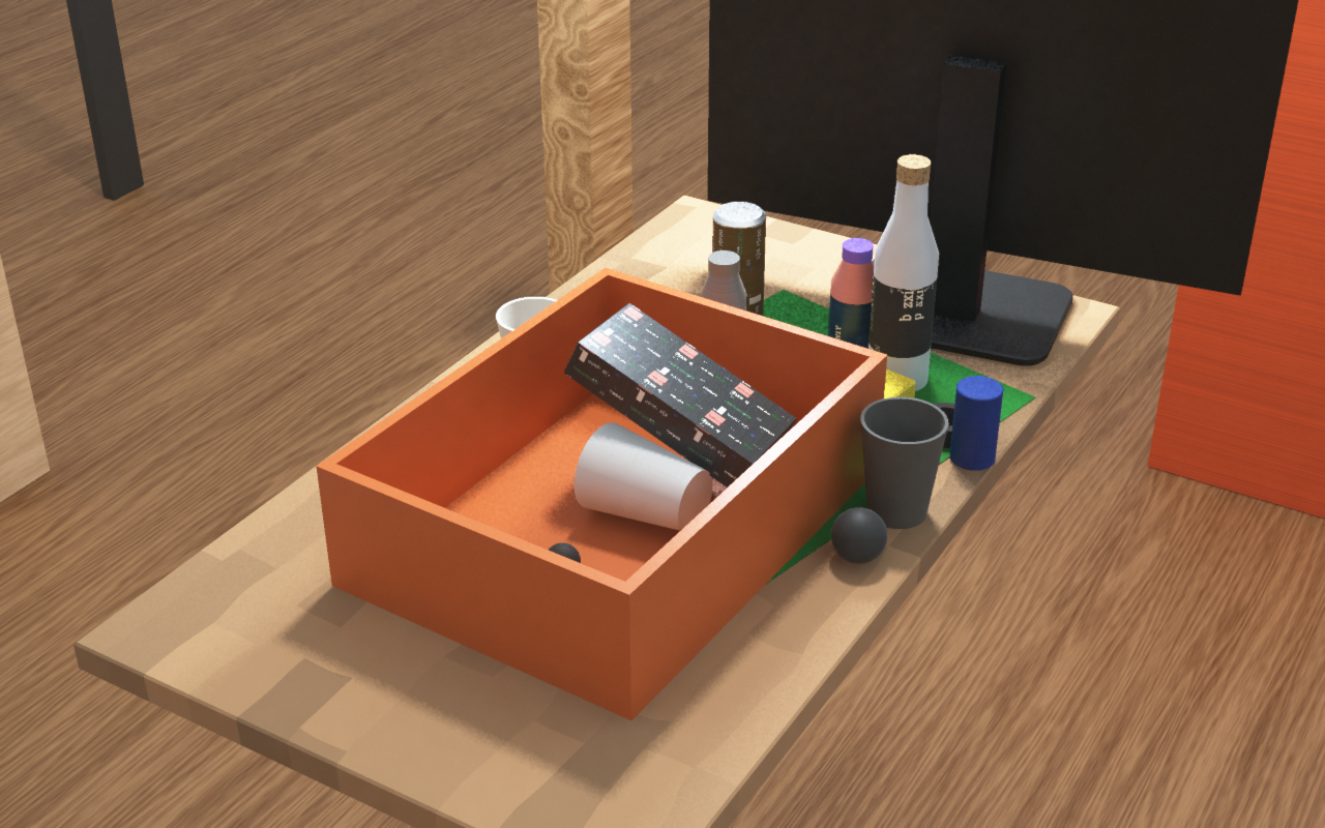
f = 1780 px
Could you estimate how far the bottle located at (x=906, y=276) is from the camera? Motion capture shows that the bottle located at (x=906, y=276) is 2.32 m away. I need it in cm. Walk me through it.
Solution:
Distance = 232.0 cm (given)
So the depth is 232.0 cm.
